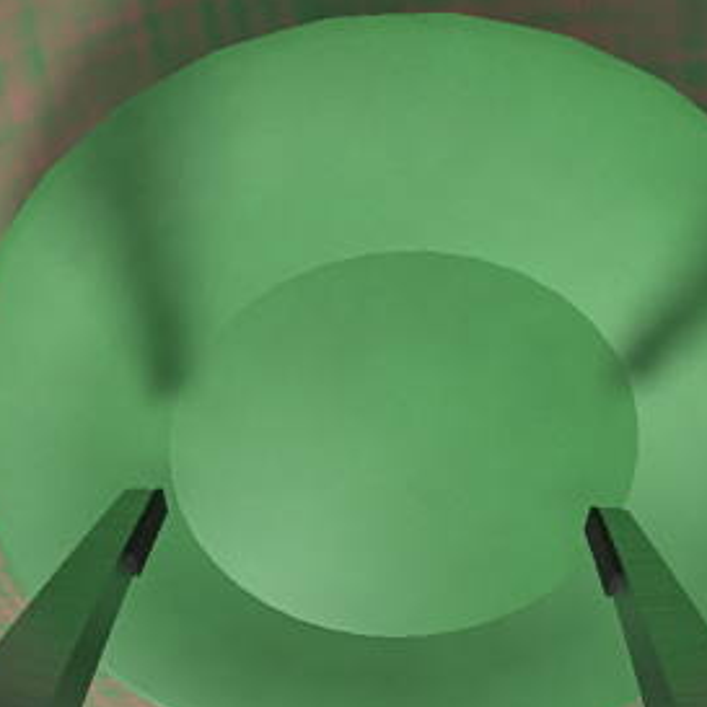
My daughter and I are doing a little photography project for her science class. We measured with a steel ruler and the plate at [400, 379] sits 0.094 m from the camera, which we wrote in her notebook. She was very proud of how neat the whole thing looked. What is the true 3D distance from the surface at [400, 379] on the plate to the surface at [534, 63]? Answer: 0.05 m.
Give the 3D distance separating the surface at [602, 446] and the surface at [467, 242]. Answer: 0.043 m.
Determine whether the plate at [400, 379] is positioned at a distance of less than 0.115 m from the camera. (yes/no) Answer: Yes.
